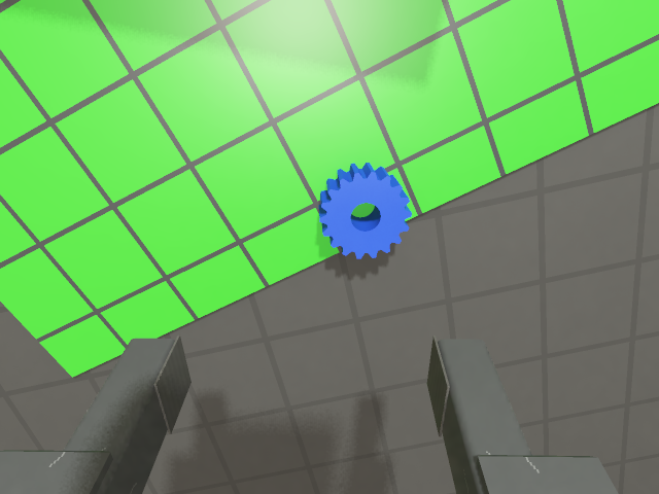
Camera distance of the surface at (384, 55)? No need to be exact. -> 18 cm
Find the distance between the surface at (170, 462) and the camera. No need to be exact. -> 27 cm
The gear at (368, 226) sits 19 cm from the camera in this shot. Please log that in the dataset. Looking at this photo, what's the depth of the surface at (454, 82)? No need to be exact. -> 18 cm
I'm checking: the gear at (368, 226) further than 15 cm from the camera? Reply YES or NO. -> YES
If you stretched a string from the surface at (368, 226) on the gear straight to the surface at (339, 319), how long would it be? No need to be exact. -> 6 cm
